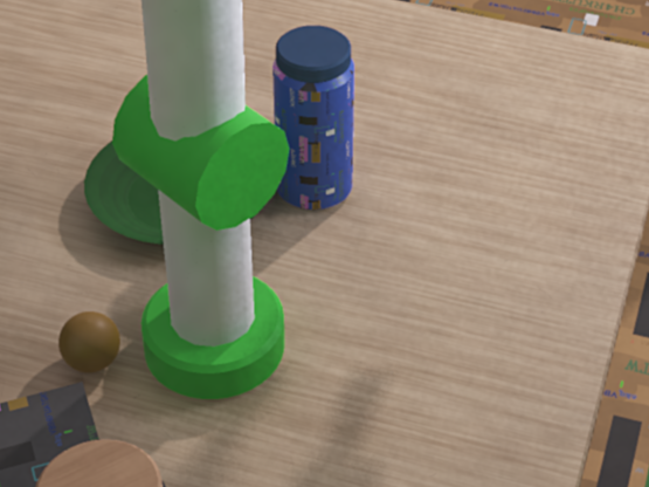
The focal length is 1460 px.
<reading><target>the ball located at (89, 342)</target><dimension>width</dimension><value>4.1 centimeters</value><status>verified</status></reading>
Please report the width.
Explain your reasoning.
Actual span = 4.1 cm (from the question)
No estimate is needed, so the answer is 4.1 cm.
